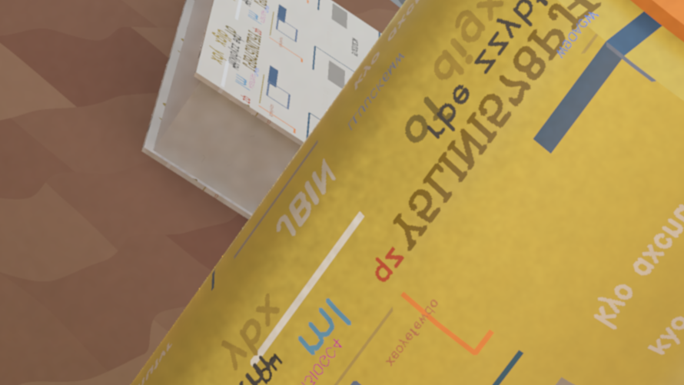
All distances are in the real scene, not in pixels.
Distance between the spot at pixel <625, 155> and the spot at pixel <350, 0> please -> Approx. 425mm.
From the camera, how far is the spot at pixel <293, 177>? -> Approx. 320mm.
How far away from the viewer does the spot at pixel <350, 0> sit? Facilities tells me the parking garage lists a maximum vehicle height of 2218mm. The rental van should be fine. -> Approx. 708mm.
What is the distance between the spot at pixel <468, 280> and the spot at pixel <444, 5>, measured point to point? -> Approx. 36mm.
